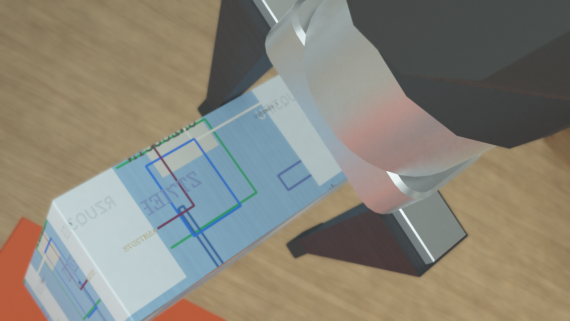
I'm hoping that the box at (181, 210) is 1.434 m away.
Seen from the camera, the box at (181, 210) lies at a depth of 0.327 m.
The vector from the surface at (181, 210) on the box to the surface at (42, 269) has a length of 0.099 m.
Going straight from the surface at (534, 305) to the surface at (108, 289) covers 1.981 m.
